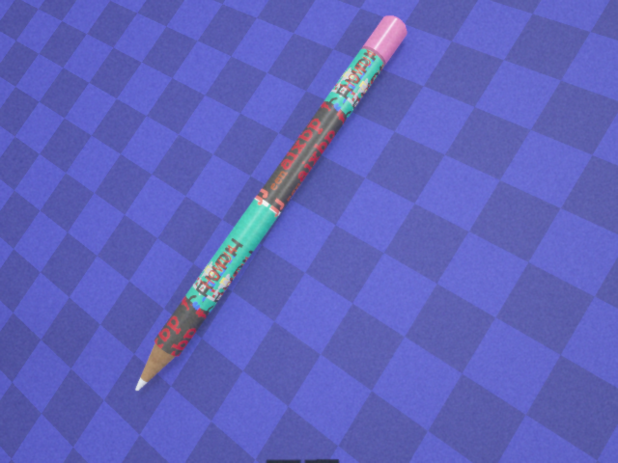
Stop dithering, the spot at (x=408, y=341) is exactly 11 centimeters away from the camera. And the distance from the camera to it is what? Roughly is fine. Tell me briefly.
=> The depth is 11 centimeters.
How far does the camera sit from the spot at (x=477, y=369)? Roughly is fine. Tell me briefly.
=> Depth: 10 centimeters.
